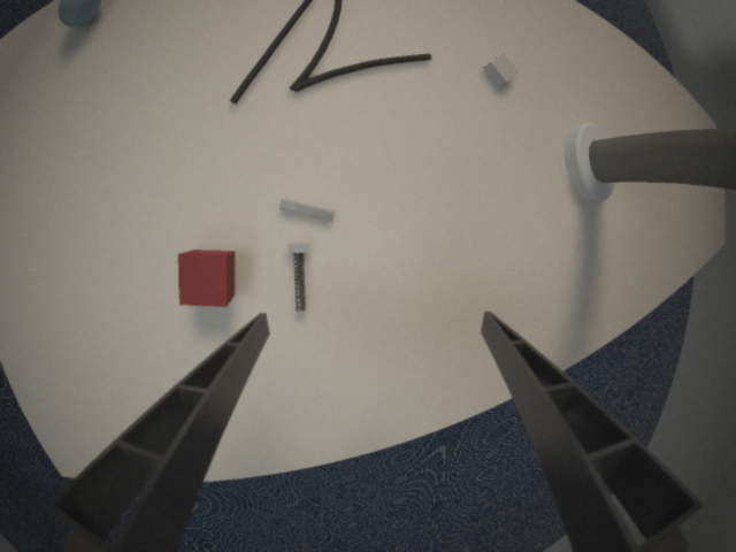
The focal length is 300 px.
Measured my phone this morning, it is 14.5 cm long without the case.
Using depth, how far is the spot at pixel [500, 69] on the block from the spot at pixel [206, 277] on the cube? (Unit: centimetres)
around 28.6cm
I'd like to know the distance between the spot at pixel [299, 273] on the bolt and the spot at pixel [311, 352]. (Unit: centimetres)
around 6.2cm
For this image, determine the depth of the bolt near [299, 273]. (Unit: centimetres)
around 19.7cm
